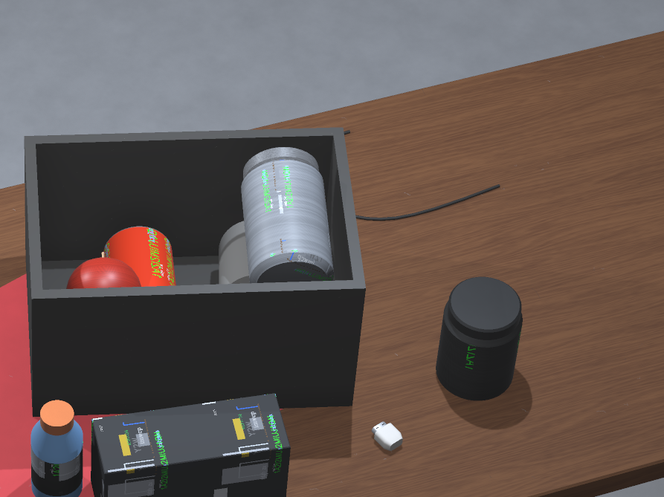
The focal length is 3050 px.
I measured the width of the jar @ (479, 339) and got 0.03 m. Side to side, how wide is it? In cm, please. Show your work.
True span ~ 3.0 cm, as given
Answer: 3.0 cm
